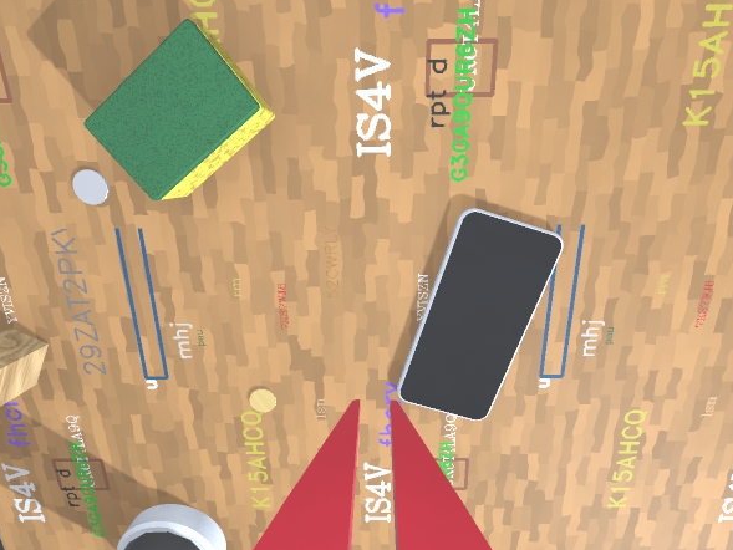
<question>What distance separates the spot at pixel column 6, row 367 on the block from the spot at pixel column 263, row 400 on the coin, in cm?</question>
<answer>Straight line: 17.5 cm.</answer>
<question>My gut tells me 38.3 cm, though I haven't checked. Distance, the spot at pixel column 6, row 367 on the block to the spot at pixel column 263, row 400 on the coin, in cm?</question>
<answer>approx 17.5 cm</answer>
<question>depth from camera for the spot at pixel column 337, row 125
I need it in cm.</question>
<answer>The camera is 24.6 cm from the spot at pixel column 337, row 125.</answer>
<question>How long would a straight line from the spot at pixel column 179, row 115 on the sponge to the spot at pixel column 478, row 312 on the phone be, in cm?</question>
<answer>That's roughly 22.9 cm.</answer>
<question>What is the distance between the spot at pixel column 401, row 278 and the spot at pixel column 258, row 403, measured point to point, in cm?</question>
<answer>My estimate is 15.6 cm.</answer>
